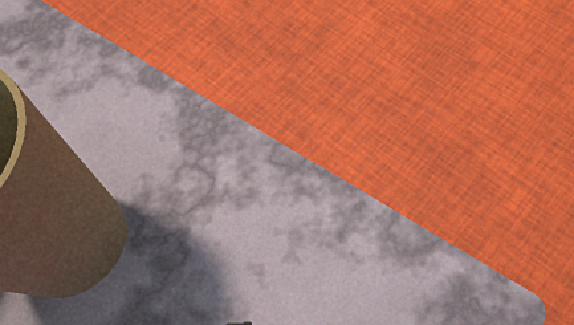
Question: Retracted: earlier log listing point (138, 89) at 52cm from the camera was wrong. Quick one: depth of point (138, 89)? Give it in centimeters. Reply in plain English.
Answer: Seen from the camera, point (138, 89) lies at a depth of 37.8 cm.

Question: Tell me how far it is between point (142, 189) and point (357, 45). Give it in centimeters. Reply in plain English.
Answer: A straight line from point (142, 189) to point (357, 45) would be 15.3 cm long.

